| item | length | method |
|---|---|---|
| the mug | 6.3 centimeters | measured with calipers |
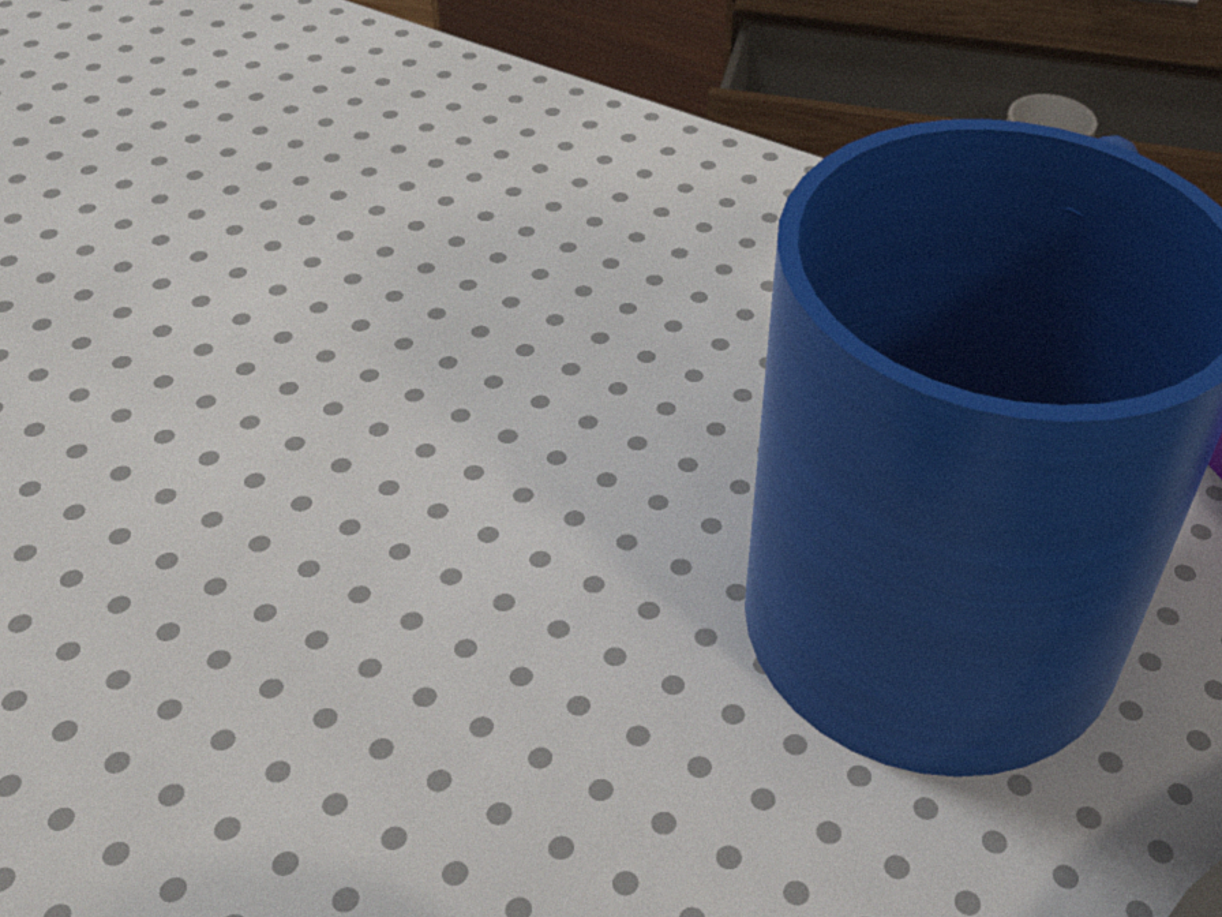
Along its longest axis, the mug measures 6.3 centimeters.
